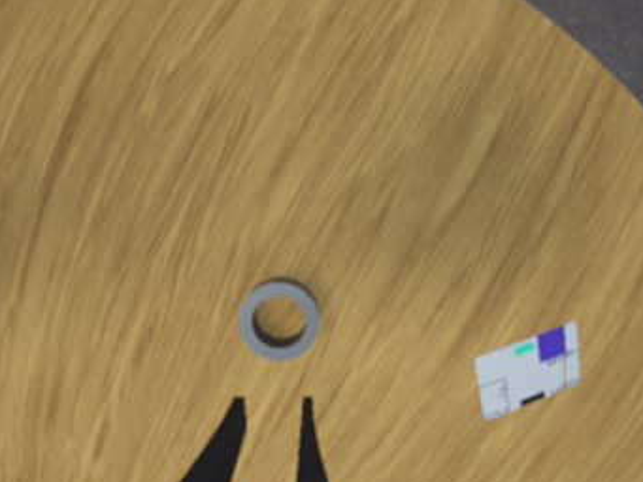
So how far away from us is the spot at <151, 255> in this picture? 24.1 cm
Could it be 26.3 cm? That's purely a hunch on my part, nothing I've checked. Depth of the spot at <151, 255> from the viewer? 24.1 cm
